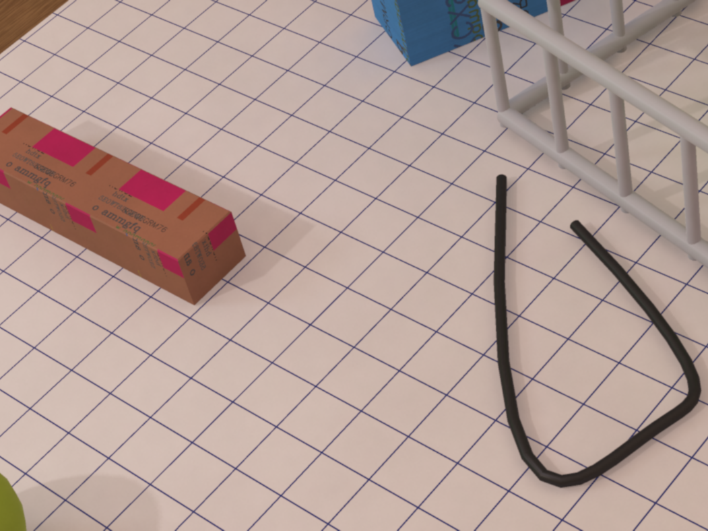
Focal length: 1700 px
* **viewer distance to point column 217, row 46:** 1121 mm
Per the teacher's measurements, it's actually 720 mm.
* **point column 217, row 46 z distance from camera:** 720 mm
